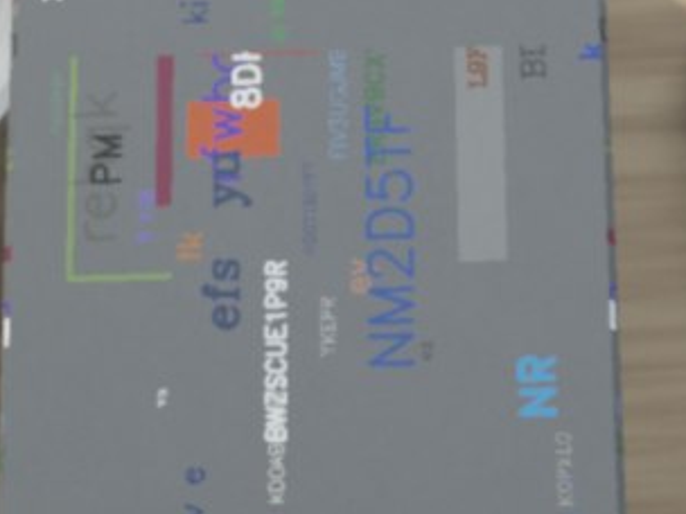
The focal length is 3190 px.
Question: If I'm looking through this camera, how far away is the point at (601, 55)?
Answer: 31.4 cm.

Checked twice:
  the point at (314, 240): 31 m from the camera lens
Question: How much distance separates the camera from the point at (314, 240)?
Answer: About 31 cm, going by the photo. Is 31 m a typo?

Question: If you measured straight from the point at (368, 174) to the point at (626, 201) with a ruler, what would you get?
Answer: I get 21.9 cm.

